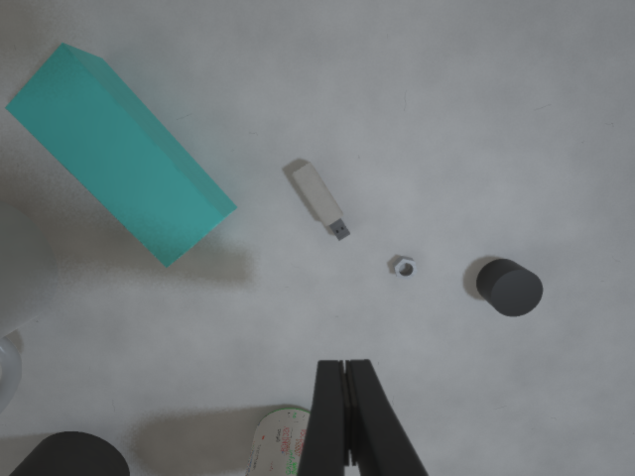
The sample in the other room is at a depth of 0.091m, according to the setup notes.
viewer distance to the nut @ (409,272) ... 0.214m
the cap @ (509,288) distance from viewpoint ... 0.198m
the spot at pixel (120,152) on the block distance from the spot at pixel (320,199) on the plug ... 0.105m
